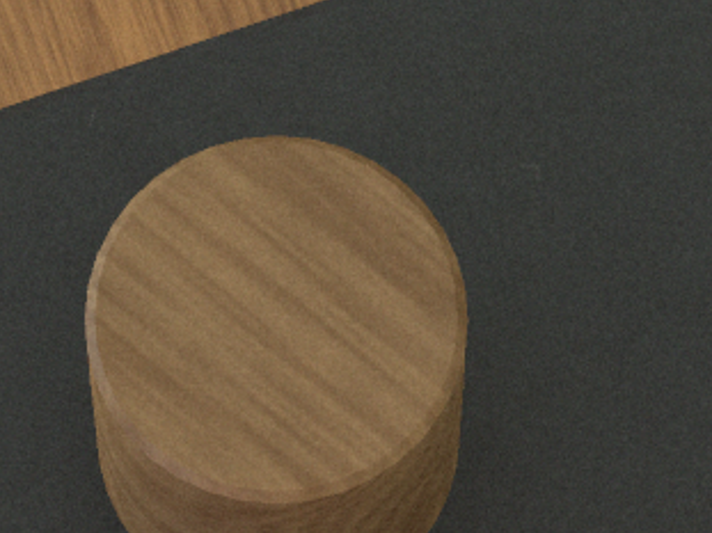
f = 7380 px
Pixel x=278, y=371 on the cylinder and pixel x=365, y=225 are 1.9 cm apart.
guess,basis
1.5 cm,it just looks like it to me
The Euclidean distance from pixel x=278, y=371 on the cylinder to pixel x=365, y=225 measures 1.9 cm.
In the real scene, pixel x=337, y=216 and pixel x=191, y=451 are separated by 3.1 cm, point to point.
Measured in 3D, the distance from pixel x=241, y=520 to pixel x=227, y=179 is 3.8 cm.
